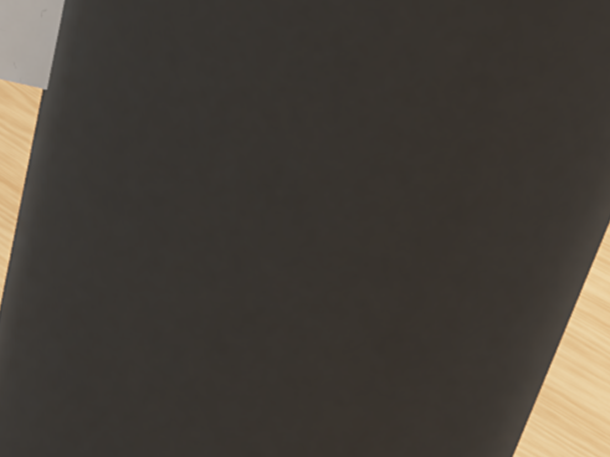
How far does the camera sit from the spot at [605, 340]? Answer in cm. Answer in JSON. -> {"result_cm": 78.9}
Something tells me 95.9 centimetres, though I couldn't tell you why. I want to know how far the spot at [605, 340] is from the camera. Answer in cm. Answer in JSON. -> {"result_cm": 78.9}
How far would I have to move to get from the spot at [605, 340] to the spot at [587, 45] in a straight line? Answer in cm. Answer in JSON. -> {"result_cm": 57.2}
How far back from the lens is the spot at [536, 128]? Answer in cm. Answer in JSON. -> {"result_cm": 23.3}
